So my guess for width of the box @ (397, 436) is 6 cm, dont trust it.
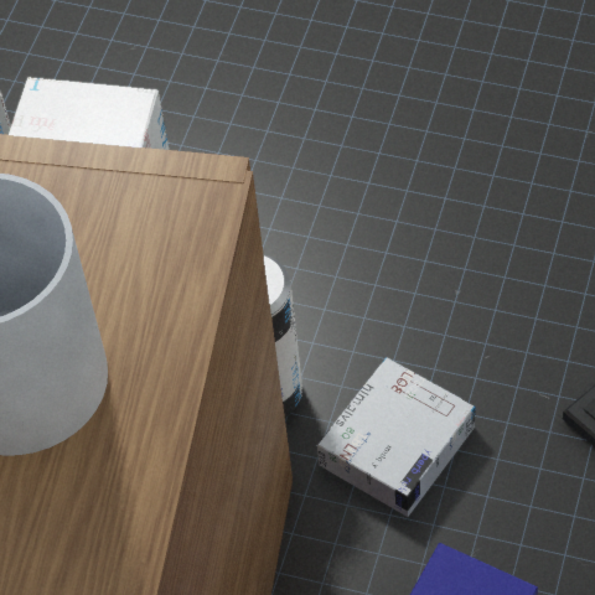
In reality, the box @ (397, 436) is 8 cm wide.
